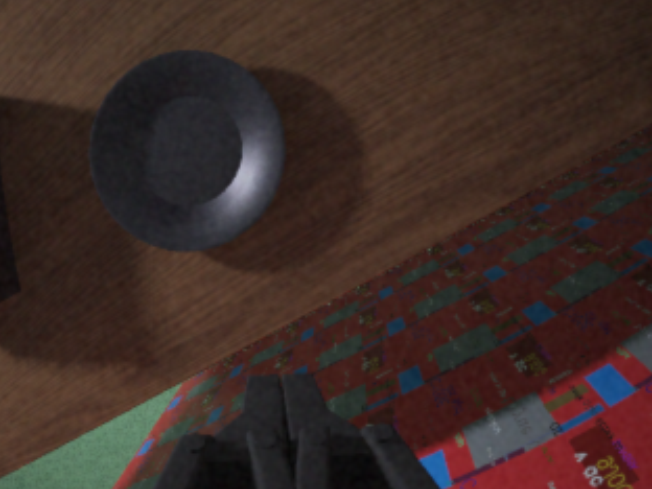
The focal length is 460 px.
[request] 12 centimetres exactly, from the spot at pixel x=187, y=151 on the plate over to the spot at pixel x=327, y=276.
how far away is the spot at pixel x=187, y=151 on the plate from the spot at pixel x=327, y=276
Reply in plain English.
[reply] Using the given value, 12 centimetres.
